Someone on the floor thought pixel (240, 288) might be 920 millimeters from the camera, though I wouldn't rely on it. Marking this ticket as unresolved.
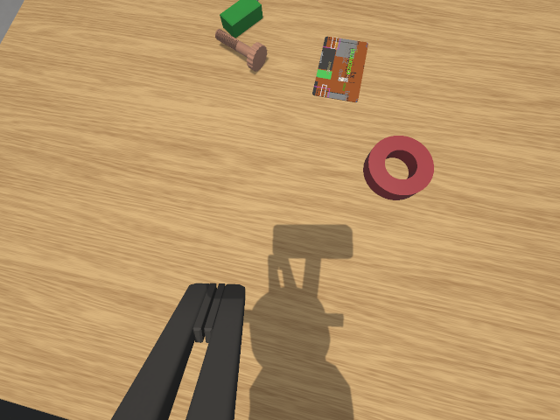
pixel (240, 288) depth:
80 millimeters.
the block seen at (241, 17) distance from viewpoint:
300 millimeters.
